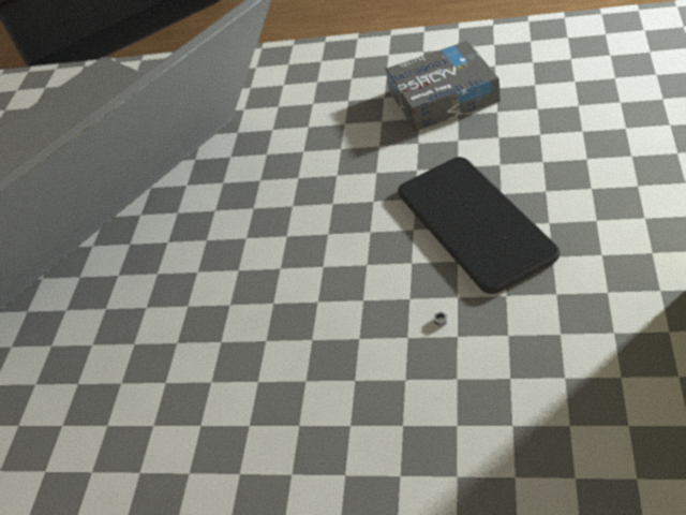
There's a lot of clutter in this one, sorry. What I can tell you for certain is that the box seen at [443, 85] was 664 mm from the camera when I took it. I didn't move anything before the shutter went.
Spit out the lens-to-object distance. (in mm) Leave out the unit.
664
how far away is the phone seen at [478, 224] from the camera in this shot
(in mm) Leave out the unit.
575
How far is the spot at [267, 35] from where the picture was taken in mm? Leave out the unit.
2228
